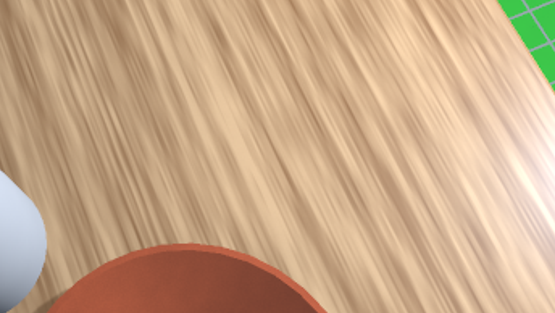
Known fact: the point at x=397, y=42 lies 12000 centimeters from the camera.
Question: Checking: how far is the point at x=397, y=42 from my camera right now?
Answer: It looks closer to 40.9 centimeters, so I'd double-check that 12000 centimeters.

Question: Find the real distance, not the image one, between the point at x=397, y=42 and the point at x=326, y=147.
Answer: Just about 6.4 centimeters.

